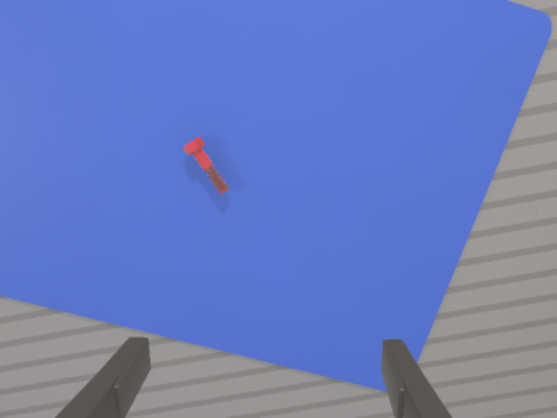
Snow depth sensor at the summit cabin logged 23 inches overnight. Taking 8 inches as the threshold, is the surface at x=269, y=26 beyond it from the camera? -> yes
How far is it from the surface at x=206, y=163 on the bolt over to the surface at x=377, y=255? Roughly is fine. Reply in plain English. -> A straight line from the surface at x=206, y=163 on the bolt to the surface at x=377, y=255 would be 5 inches long.
